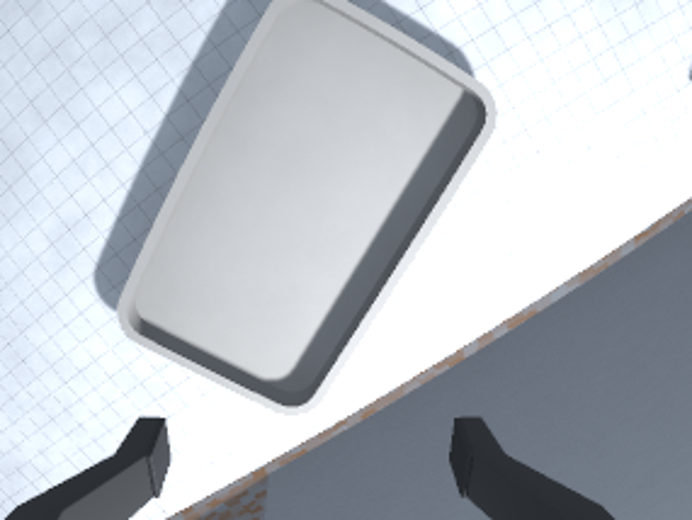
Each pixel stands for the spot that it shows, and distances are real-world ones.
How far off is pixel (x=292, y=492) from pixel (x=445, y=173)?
84.6 centimetres
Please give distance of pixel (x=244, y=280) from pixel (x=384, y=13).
20.5 centimetres
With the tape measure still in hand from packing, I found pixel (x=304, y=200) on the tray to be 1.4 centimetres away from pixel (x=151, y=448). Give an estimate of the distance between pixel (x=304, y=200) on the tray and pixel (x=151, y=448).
That 1.4 centimetres doesn't fit this picture. I'd estimate 28.6 centimetres.
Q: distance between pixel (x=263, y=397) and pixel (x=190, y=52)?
24.3 centimetres
